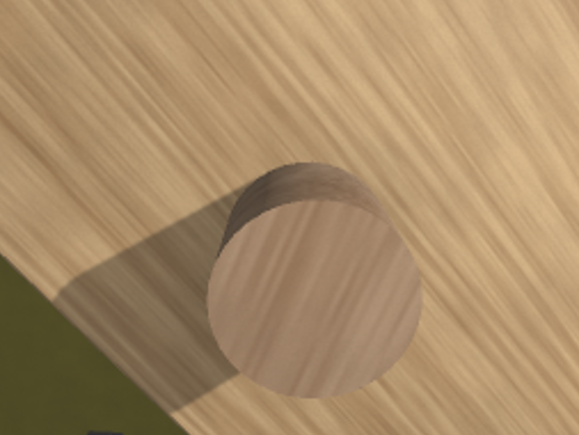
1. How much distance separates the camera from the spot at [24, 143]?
It's roughly 197 millimetres from the lens.
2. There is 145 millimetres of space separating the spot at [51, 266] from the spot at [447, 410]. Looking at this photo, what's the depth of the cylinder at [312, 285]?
It's 148 millimetres away.
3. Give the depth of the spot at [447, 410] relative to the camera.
The camera is 214 millimetres from the spot at [447, 410].
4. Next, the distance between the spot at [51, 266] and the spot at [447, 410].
That's given as 145 millimetres.
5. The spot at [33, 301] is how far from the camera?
The depth is 1149 millimetres.
